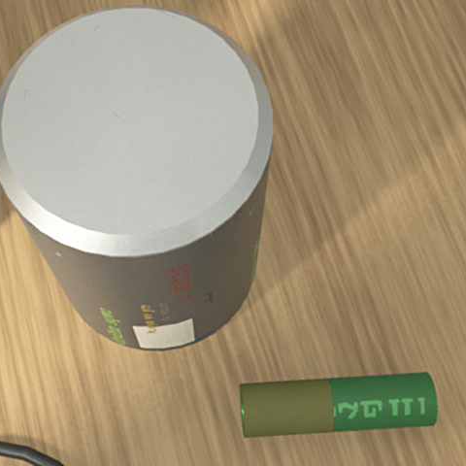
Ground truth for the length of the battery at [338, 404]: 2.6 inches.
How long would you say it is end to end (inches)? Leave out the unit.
2.6
